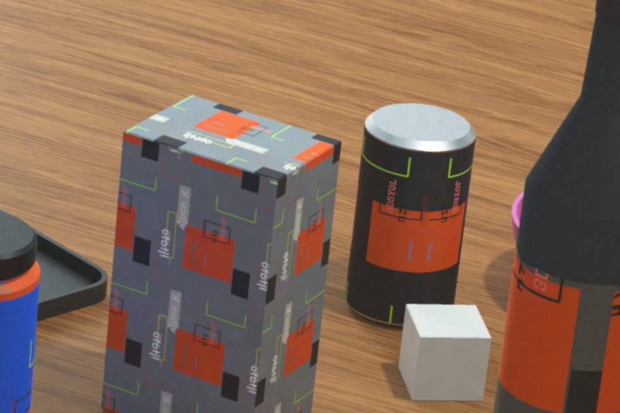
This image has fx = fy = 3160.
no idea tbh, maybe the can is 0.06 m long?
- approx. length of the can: 0.13 m
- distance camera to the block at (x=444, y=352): 1.8 m
